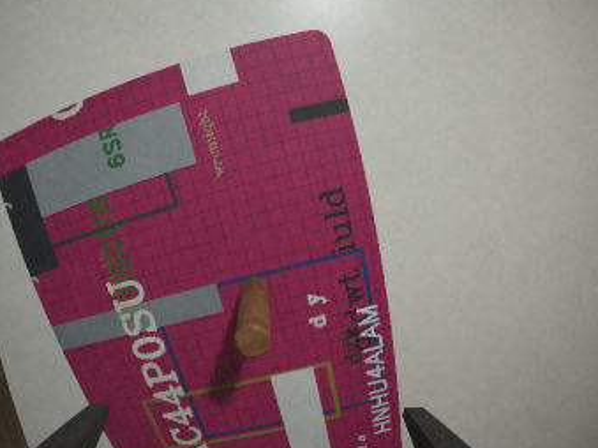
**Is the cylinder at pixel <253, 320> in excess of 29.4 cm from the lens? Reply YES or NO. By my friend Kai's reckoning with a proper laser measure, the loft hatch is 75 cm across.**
NO

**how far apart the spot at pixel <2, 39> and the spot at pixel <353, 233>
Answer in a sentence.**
The vector from the spot at pixel <2, 39> to the spot at pixel <353, 233> has a length of 28.7 cm.

